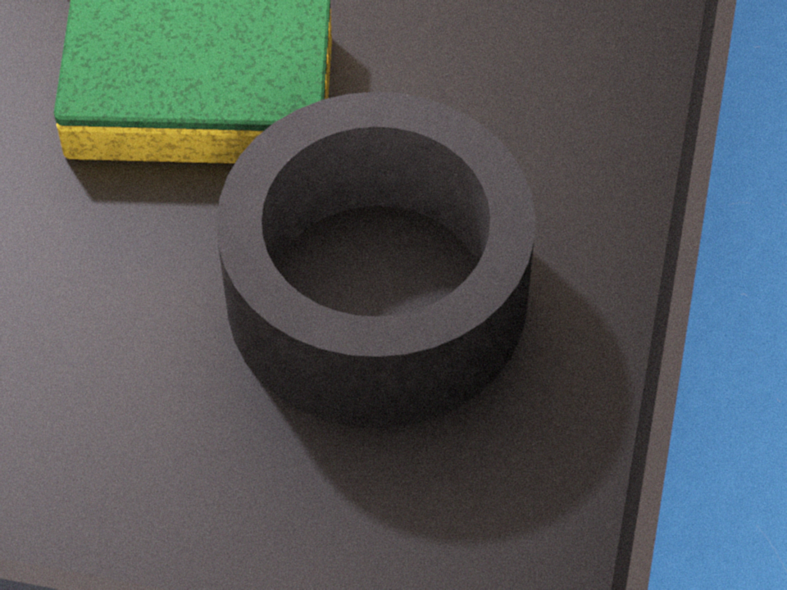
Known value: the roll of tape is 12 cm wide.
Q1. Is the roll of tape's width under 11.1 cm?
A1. no

